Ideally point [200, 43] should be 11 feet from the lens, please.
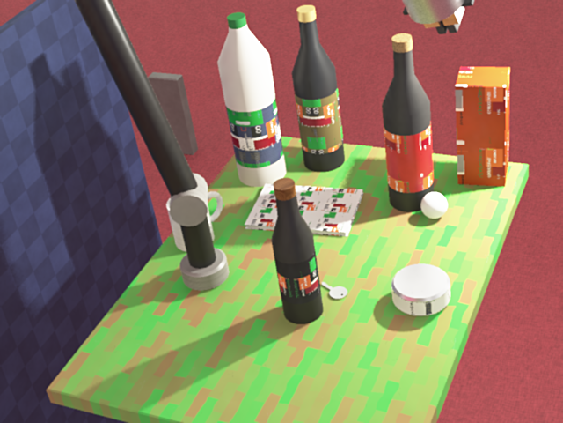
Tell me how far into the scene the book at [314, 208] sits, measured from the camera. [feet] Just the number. 5
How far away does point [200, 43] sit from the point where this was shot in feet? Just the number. 14
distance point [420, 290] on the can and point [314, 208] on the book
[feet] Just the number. 1
